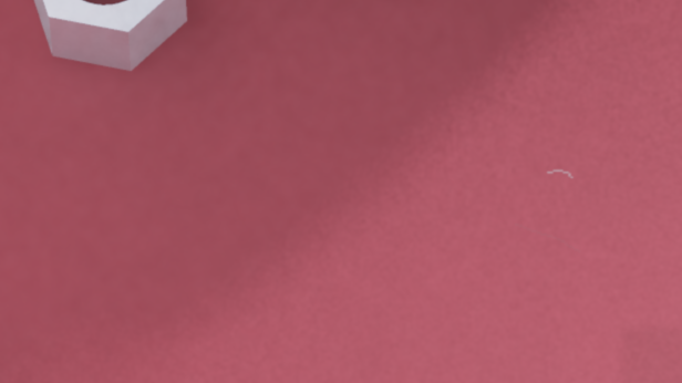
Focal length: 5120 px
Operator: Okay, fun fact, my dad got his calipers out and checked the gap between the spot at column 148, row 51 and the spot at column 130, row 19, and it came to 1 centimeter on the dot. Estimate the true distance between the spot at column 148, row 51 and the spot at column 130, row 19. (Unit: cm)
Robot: 1 centimeter
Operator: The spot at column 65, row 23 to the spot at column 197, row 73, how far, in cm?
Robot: approximately 2.1 centimeters
